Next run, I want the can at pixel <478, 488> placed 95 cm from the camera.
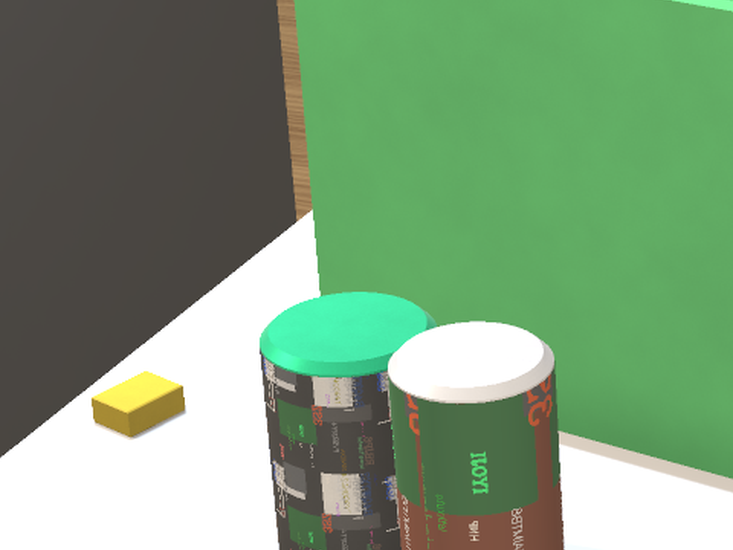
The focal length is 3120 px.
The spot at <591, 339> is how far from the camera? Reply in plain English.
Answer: 139 cm.
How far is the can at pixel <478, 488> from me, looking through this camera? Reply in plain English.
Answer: I'd estimate 122 cm.
